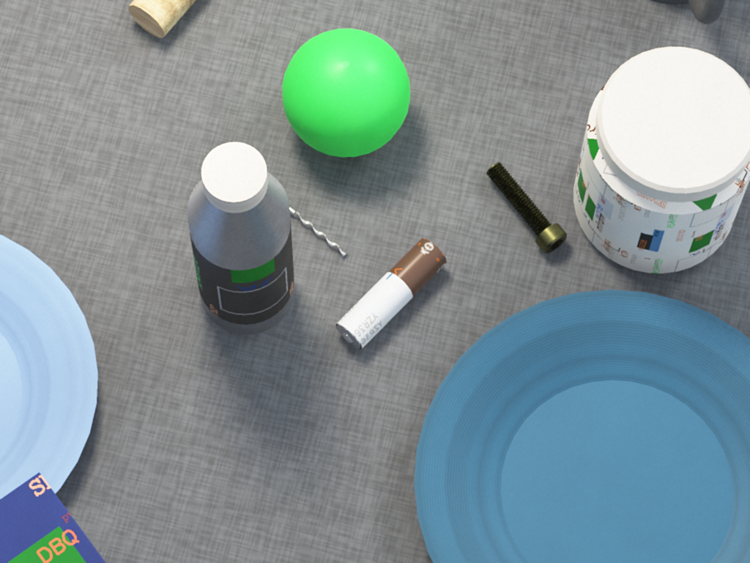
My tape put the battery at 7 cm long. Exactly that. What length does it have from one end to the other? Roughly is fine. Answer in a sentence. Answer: The answer is 7 cm.
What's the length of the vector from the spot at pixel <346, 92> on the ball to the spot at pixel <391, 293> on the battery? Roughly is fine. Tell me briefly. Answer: Straight line: 11 cm.
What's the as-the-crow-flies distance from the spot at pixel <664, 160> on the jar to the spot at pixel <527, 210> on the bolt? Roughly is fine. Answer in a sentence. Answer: It comes to 11 cm.
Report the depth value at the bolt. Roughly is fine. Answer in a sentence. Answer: It's 129 cm away.
